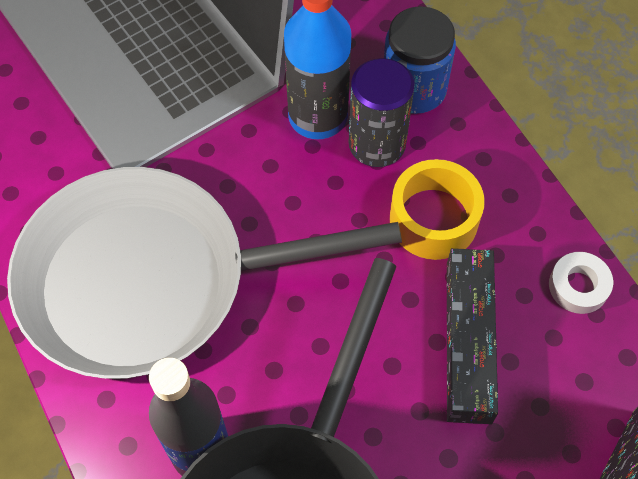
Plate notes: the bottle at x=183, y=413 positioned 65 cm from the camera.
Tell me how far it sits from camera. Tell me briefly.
Based on your figure, 65 cm.
